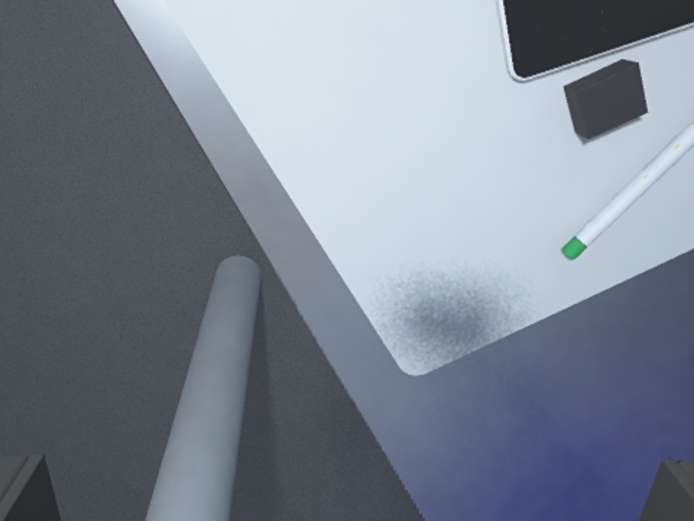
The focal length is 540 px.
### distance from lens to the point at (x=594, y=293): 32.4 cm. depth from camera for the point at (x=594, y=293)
32.4 cm

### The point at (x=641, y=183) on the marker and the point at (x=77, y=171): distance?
Around 67.8 cm

